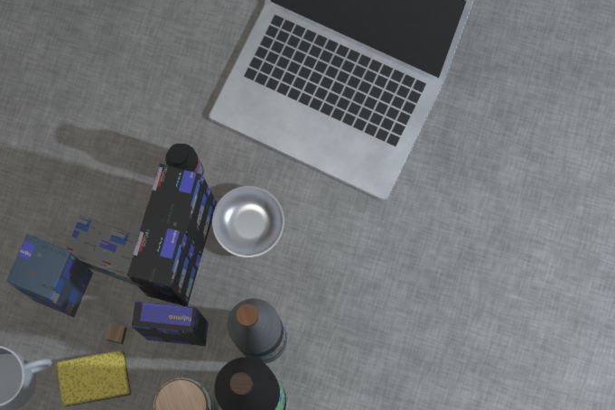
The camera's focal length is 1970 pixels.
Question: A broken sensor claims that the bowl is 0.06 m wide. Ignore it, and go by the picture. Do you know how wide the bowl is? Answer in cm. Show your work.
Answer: Distance from the camera ≈ 303.8 cm
Opposite edges: (212, 221), (284, 221)
Size in pixels = 284 − 212 = 72 px
True size = distance from the camera × size in pixels ÷ focal length = 303.8 × 72 ÷ 1970 = 11.1 cm
